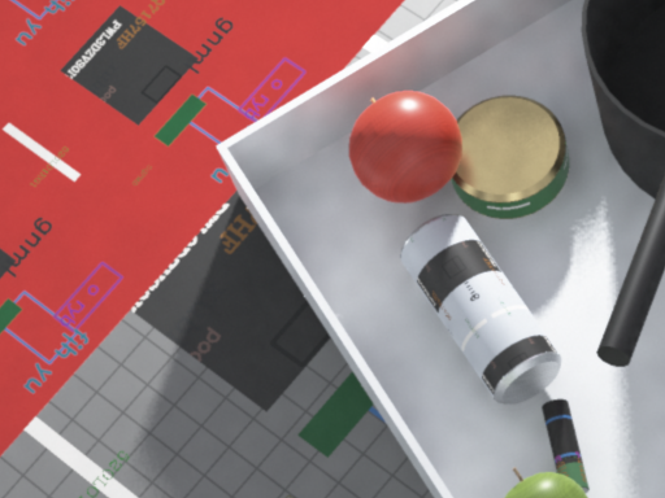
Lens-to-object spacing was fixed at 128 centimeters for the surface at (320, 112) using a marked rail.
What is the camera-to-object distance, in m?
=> 1.28 m
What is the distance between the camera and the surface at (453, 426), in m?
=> 1.23 m
